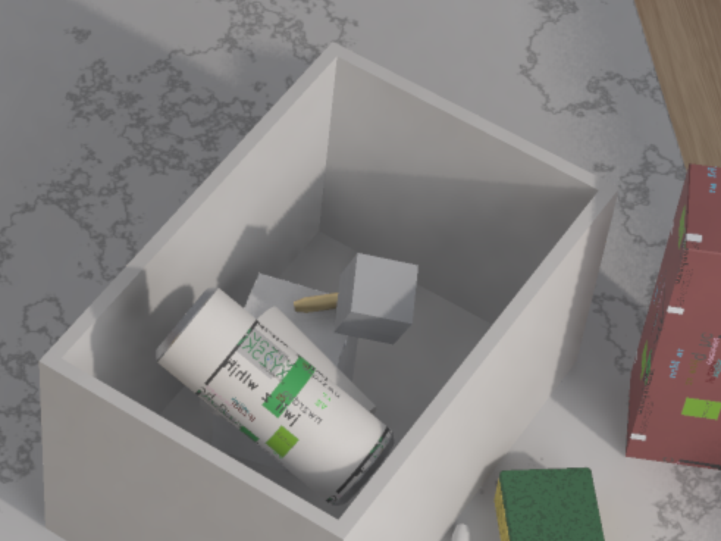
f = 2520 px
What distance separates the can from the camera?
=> 137cm.
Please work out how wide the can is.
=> 5cm.
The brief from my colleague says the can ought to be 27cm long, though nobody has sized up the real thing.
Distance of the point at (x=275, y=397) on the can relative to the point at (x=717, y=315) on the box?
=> 27cm.
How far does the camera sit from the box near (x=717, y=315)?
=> 144cm.
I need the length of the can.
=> 13cm.
